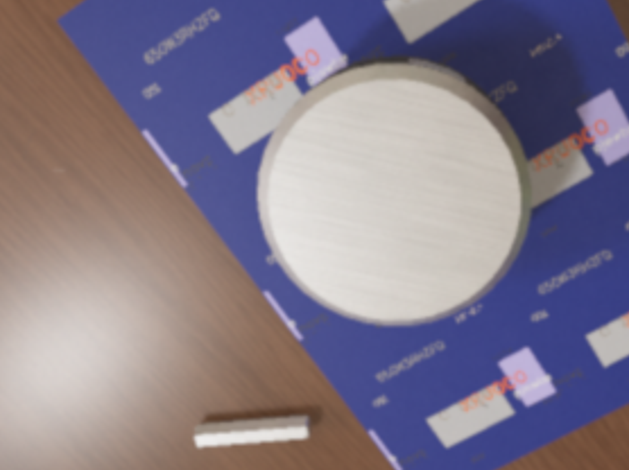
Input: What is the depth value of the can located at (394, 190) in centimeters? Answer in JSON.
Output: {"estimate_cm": 20.7}
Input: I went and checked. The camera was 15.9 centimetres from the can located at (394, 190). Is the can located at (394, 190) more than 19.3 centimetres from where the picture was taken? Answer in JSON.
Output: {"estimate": false}
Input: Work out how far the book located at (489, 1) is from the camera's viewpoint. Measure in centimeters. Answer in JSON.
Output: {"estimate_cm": 16.6}
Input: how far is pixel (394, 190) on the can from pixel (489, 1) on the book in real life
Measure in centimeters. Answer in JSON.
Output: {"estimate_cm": 5.5}
